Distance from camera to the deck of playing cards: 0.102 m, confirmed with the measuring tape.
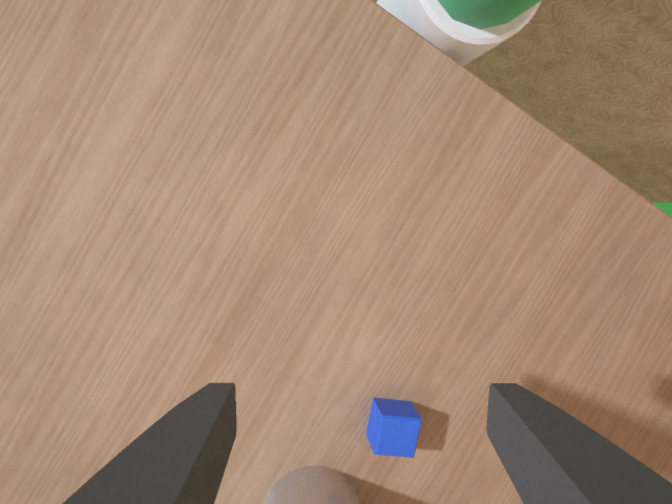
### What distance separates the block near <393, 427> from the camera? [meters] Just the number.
0.309

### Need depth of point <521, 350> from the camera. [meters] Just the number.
0.348

